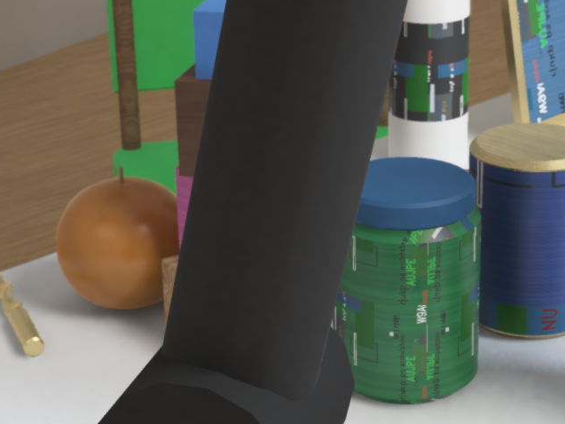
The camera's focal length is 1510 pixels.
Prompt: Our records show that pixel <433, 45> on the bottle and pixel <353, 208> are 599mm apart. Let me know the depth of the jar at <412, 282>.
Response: about 771mm

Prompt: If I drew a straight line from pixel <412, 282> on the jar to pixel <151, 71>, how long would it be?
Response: about 1419mm

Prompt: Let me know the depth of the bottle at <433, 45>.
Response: about 1091mm

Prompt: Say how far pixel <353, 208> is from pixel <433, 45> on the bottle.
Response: 599mm

